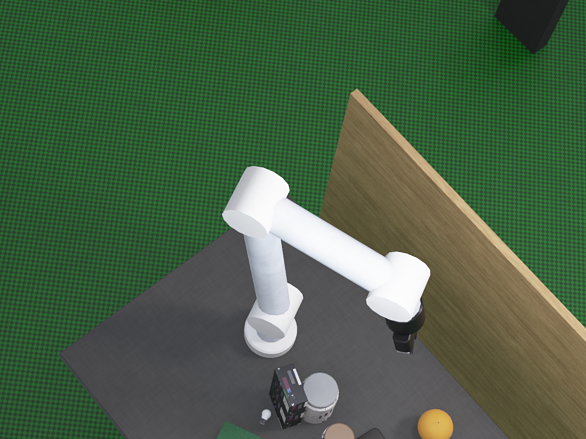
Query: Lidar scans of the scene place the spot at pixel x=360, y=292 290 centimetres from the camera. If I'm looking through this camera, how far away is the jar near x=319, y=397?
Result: The camera is 266 centimetres from the jar near x=319, y=397.
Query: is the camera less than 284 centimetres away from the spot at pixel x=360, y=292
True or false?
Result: False.
